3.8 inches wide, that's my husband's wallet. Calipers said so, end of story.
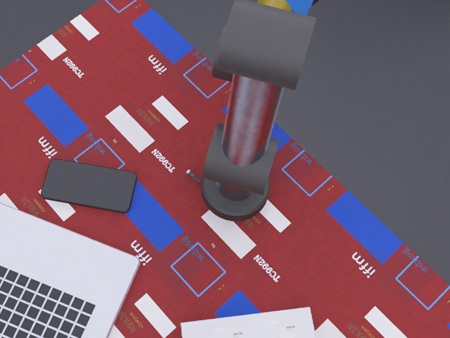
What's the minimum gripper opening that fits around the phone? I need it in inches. roughly 2.9 inches
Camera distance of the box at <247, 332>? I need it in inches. Around 35.8 inches.
